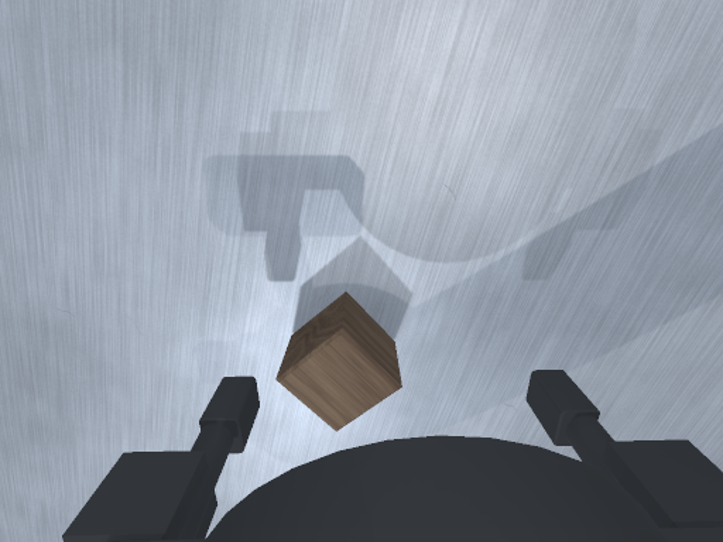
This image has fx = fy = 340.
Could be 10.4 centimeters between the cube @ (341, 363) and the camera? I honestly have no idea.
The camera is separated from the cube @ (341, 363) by 11.5 centimeters.
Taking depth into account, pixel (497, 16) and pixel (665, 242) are 10.4 centimeters apart.
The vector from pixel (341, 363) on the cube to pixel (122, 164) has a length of 10.4 centimeters.
